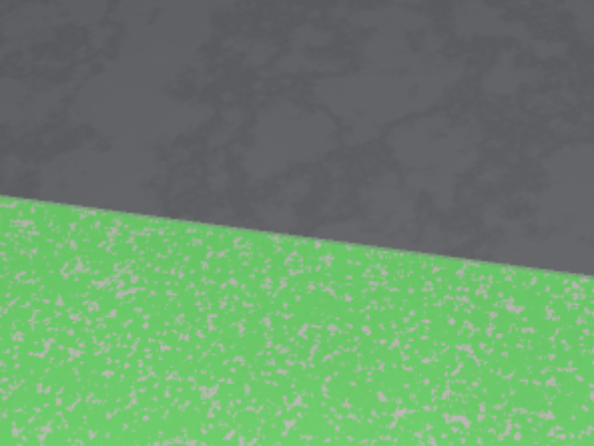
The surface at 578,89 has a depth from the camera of 124.4 centimetres.
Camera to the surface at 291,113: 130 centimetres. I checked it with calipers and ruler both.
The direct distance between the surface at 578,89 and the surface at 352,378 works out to 117.1 centimetres.
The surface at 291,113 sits 130 centimetres from the camera.
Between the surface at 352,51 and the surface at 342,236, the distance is 28.6 centimetres.
